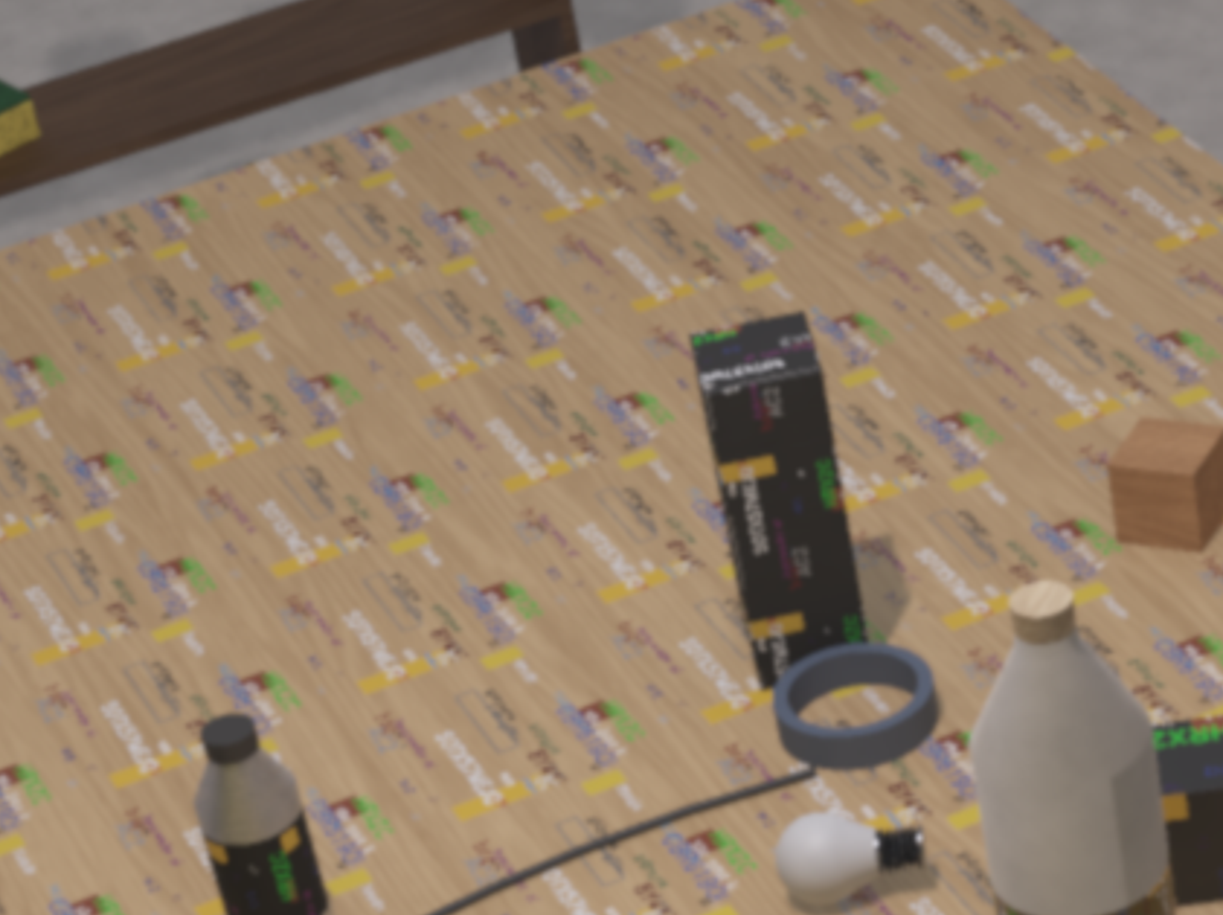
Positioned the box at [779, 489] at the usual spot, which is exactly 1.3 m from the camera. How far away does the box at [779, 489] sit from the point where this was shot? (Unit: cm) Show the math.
Depth ~ 130.0 cm (given)
Answer: 130.0 cm
